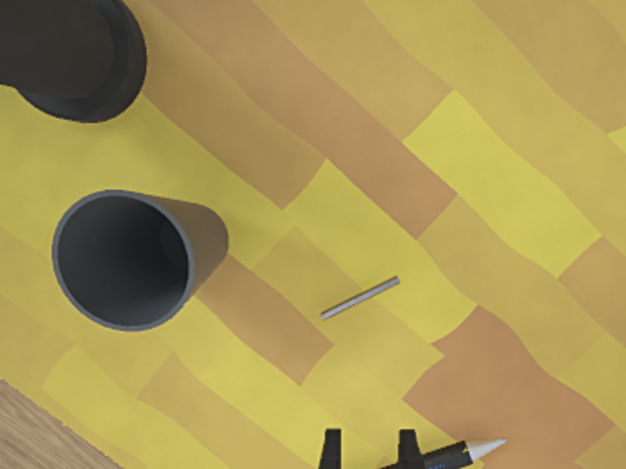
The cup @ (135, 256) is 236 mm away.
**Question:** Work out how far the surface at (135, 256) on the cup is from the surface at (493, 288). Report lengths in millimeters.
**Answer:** about 181 mm

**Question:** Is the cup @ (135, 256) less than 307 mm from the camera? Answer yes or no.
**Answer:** yes

